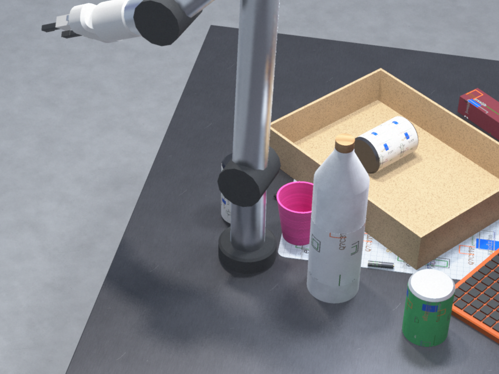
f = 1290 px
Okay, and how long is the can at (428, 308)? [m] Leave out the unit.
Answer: 0.13
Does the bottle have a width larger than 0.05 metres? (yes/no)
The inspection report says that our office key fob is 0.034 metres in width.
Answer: Yes.
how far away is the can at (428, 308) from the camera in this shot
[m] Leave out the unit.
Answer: 2.02
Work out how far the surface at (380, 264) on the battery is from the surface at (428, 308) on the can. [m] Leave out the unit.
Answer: 0.21
